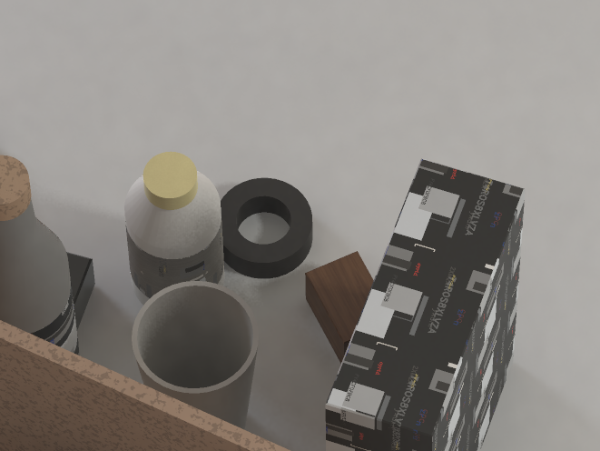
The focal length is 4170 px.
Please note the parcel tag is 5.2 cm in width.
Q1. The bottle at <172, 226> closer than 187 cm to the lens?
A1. No

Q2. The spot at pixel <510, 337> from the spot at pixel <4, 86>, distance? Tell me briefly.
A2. About 36 cm.

